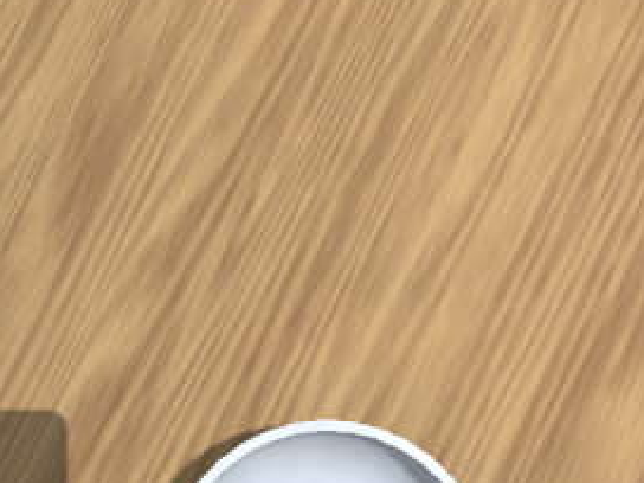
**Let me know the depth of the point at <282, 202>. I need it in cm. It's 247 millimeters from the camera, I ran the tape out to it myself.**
24.7 centimeters

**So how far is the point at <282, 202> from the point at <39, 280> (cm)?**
about 10.2 centimeters

